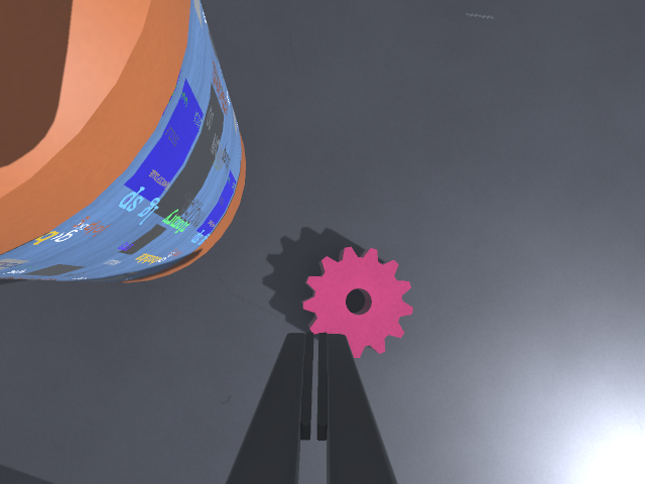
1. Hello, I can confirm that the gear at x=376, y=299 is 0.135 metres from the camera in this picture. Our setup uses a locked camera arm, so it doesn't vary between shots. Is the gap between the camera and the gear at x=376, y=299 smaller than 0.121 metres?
No.
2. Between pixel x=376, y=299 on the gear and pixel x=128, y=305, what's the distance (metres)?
Approximately 0.072 metres.
